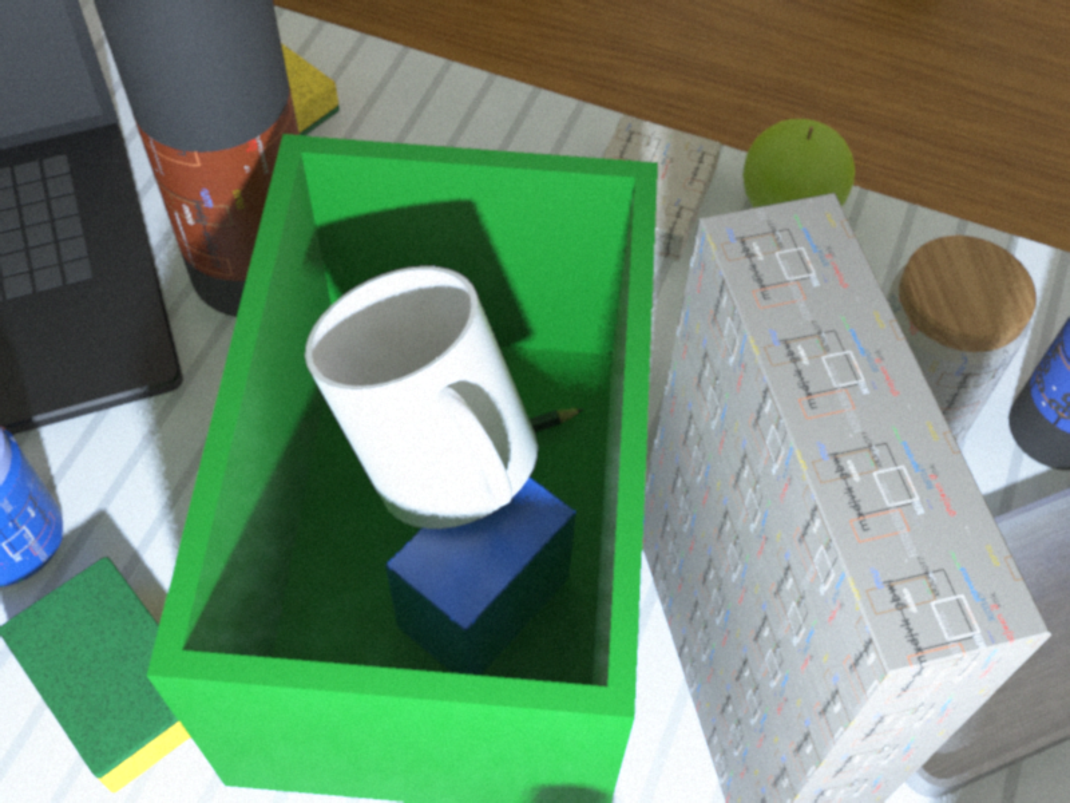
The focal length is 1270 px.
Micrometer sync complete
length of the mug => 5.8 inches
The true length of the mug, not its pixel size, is 5.8 inches.
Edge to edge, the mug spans 3.7 inches.
